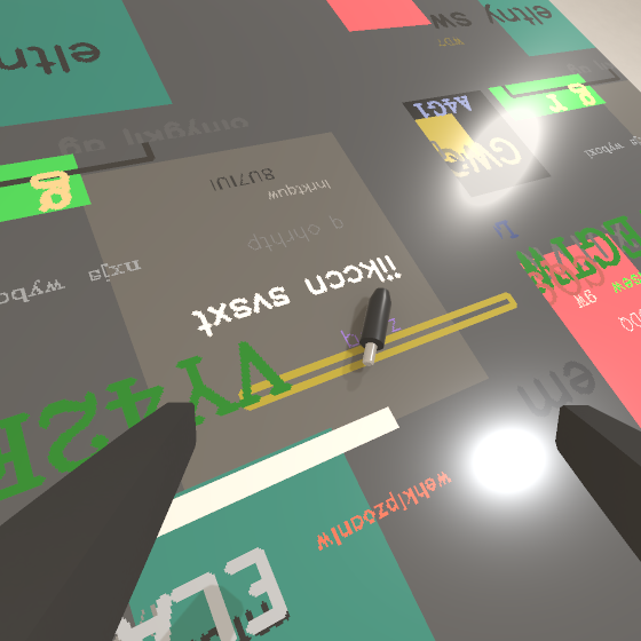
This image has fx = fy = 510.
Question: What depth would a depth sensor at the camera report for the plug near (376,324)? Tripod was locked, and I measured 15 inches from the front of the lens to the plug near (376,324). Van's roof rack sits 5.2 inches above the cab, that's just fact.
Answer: 15 inches

